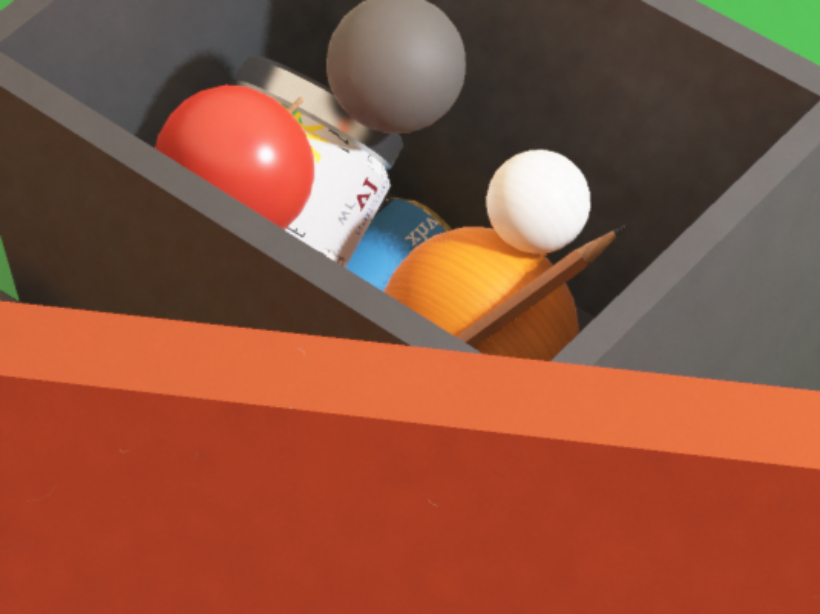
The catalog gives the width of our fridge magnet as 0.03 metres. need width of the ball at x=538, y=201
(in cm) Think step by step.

Depth ≈ 109.7 cm
Endpoints: (501, 238), (574, 165)
Span in pixels = √((574 - 501)² + (238 - 165)²) = 103 px
Focal length ≈ 2780 px
Physical span = depth × span in pixels / focal length = 109.7 × 103 / 2780 = 4.1 cm
